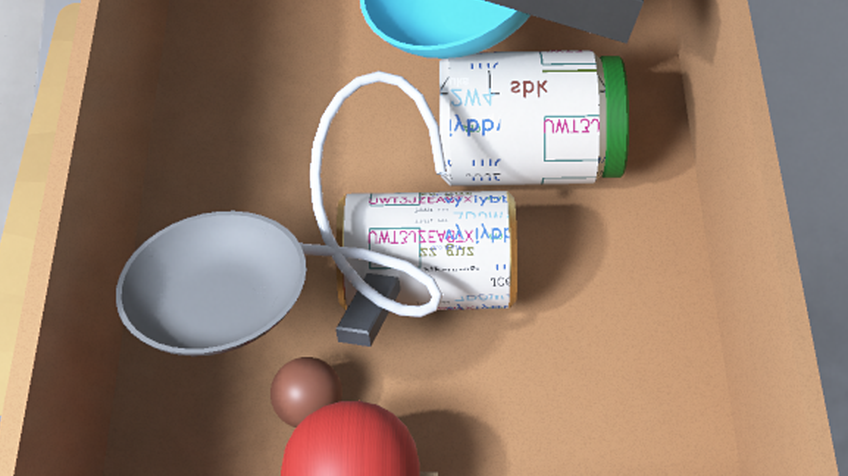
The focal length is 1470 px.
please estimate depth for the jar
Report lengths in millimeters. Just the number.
943
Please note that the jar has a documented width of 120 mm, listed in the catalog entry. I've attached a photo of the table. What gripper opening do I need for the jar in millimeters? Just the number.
120
